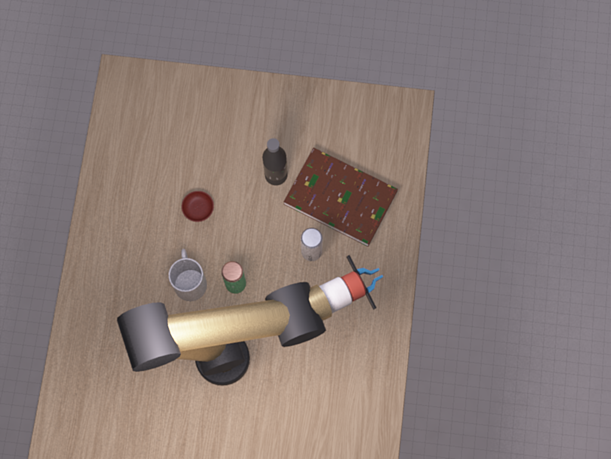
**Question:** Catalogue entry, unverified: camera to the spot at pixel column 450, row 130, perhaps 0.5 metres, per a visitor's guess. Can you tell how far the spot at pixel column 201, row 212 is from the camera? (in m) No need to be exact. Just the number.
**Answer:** 3

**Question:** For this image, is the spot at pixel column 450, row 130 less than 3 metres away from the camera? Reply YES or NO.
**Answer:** NO

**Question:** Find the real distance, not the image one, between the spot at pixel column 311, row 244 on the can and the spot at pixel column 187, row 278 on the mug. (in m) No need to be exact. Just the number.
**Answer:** 0.3

